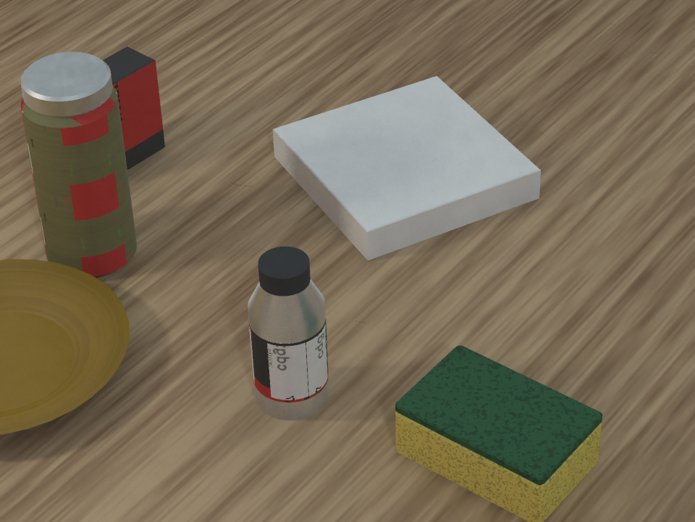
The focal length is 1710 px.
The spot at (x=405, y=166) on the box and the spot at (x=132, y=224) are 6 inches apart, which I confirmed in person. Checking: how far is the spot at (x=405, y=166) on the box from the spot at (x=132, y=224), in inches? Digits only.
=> 6
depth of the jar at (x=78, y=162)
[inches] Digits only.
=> 33.4
